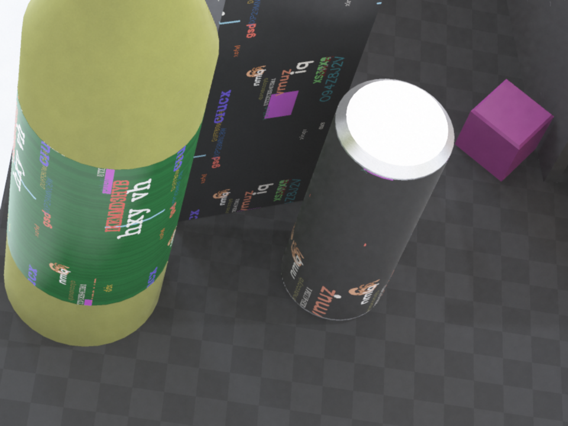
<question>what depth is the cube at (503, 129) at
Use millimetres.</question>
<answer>800 mm.</answer>
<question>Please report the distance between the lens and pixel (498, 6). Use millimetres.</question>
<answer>891 mm.</answer>
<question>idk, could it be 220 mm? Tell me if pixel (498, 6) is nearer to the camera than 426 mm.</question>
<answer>No.</answer>
